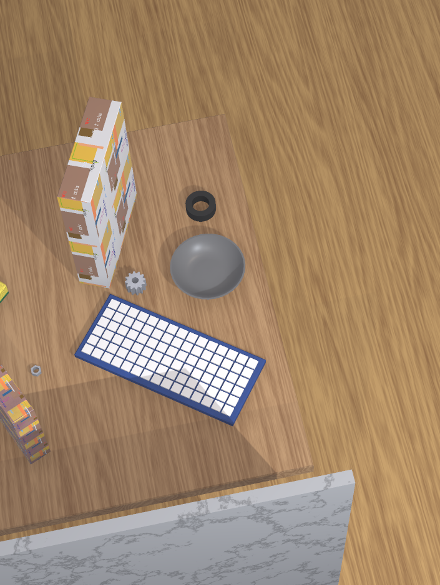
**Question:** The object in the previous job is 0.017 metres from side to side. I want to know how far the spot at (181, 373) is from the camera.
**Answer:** 2.26 metres

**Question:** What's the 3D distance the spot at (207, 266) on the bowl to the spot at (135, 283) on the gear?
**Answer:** 0.13 metres

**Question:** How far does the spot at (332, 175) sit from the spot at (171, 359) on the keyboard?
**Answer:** 1.12 metres

